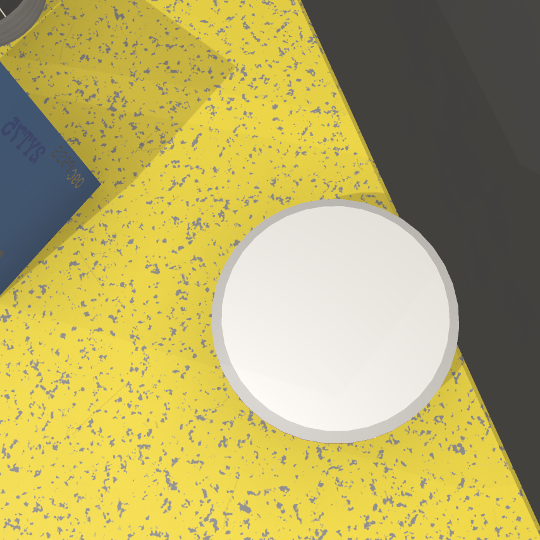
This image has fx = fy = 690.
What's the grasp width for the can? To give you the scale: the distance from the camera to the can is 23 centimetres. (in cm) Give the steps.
Depth = 23.0 cm (given)
Edge pixels: (212, 321), (458, 321)
Size in pixels = 458 - 212 = 246 px
Actual size = depth * size in pixels / focal length = 23.0 * 246 / 690 = 8.2 cm
